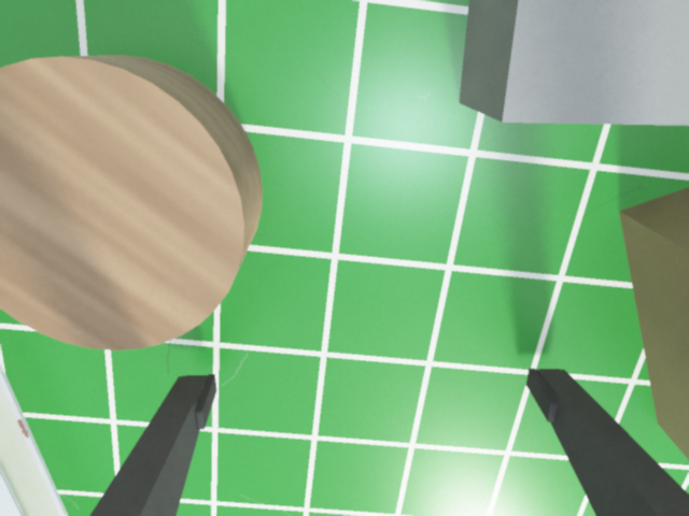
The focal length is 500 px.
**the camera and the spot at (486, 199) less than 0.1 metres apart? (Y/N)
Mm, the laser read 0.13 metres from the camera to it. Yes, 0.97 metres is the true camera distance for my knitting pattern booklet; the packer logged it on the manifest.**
N.

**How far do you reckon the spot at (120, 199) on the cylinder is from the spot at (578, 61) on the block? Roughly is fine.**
Around 0.09 metres.

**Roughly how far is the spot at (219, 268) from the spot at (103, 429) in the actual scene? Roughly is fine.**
Around 0.09 metres.

